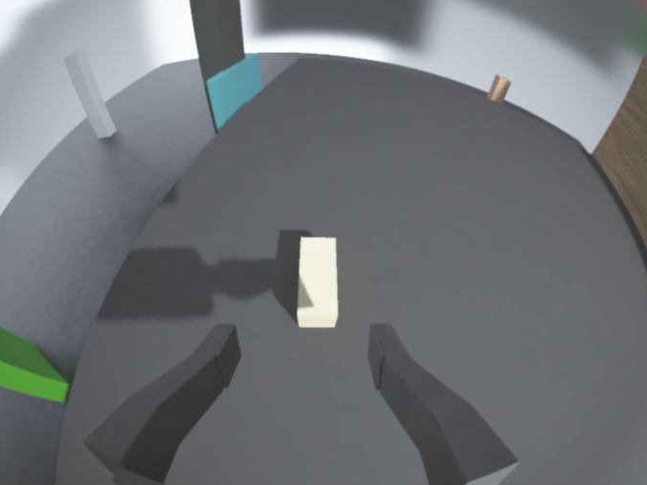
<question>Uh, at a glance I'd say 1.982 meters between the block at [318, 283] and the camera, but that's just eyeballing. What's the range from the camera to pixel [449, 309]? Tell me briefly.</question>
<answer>Maybe 0.206 meters.</answer>
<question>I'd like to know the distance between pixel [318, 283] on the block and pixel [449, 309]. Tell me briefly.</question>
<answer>0.123 meters or so.</answer>
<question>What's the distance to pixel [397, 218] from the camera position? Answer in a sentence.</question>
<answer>The camera is 0.263 meters from pixel [397, 218].</answer>
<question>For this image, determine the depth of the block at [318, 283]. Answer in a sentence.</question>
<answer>It's about 0.185 meters away.</answer>
